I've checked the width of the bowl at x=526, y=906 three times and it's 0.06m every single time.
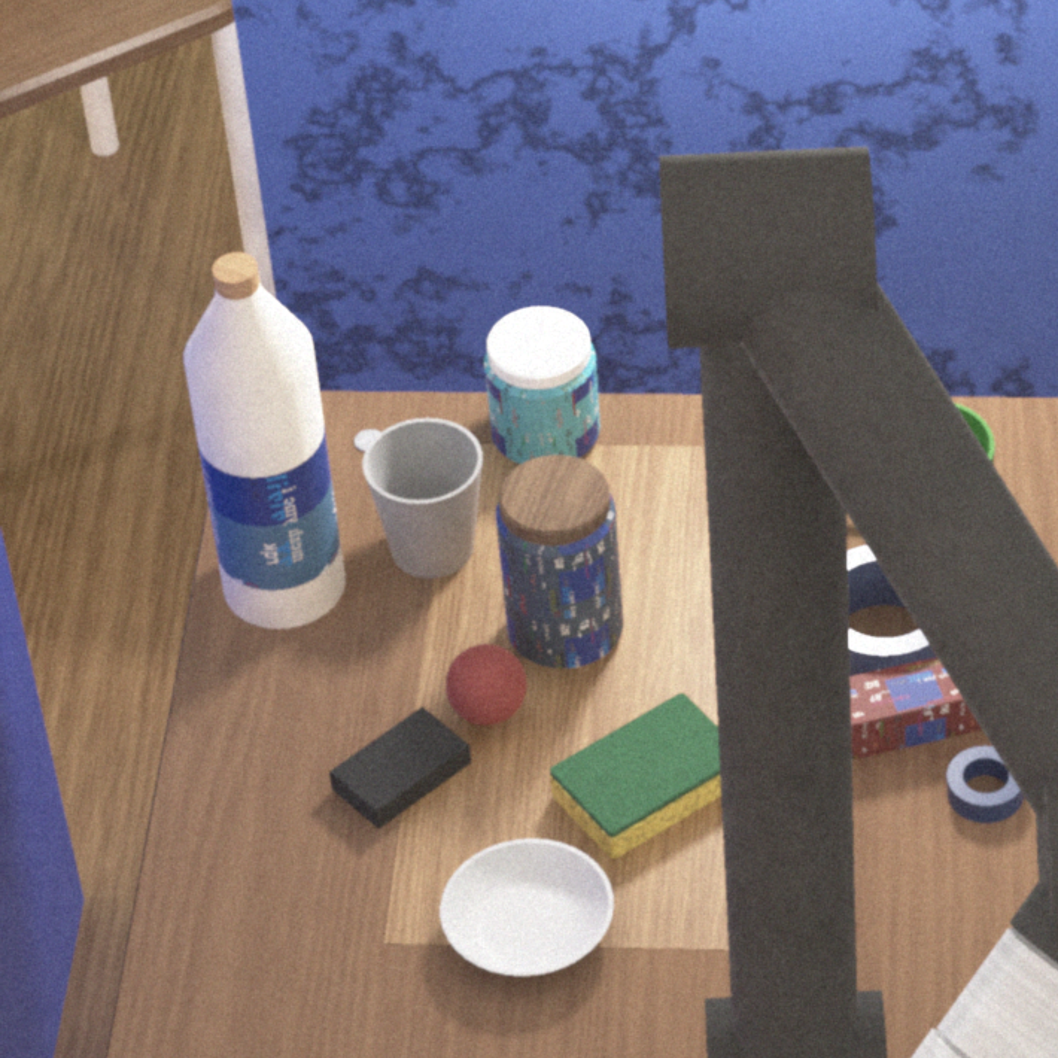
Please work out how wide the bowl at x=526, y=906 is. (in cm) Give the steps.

Physical span = 6.0 cm, as given
No estimate is needed, so the answer is 6.0 cm.
